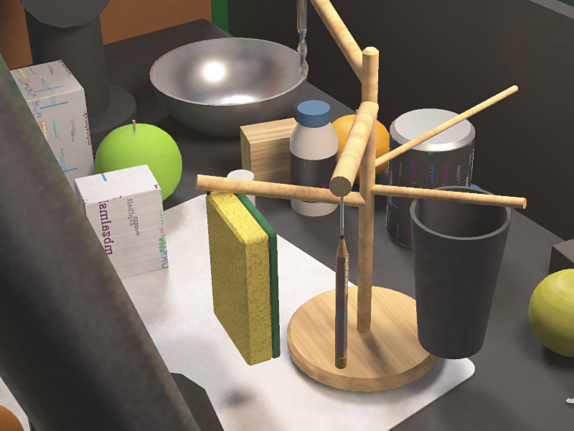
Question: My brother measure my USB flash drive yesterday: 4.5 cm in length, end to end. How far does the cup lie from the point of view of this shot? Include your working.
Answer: True size ≈ 11.4 cm
Edge pixels: (446, 358), (461, 202)
Apparent size = √((461 - 446)² + (358 - 202)²) = 157 px
Focal length ≈ 1070 px
Distance = focal length · true size / apparent size = 1070 · 11.4 / 157 = 77.7 cm
